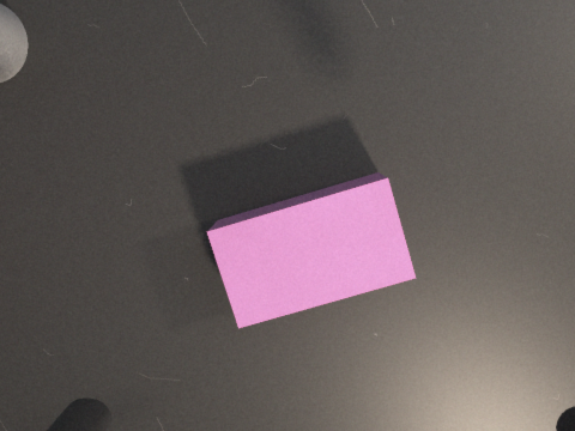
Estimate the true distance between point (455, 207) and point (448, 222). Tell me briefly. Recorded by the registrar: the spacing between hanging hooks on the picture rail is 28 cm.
0.7 cm or so.
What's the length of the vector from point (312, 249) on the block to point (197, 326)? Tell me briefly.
approx 6.8 cm
